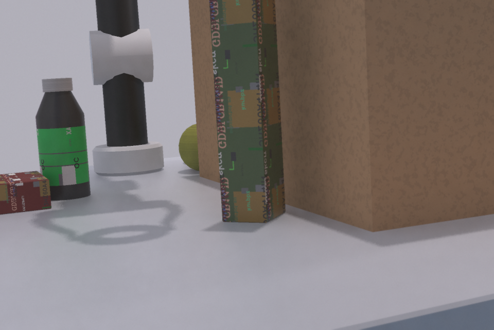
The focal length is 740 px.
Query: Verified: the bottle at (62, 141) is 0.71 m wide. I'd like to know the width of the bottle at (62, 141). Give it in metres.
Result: 0.71 m can't be right. It looks like about 0.047 m.
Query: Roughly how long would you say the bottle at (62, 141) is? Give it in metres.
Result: 0.122 m.
